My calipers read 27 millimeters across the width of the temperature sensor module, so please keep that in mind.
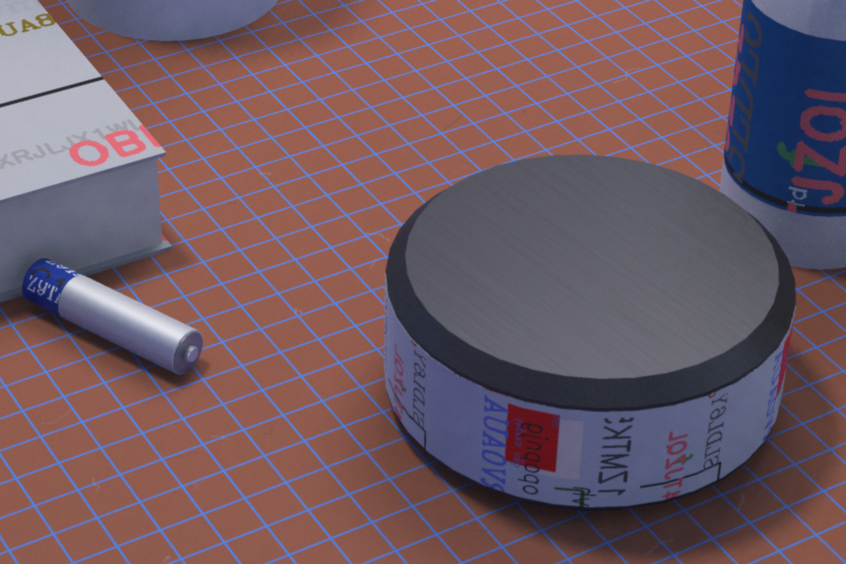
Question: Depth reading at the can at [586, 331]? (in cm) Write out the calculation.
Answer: Physical size: about 8.2 cm
Endpoints: (385, 330), (791, 335)
Size in pixels = sqrt((791 - 385)^2 + (335 - 330)^2) = 406 px
Focal length: about 2240 px
Distance = focal length * physical size / size in pixels = 2240 * 8.2 / 406 = 45.2 cm
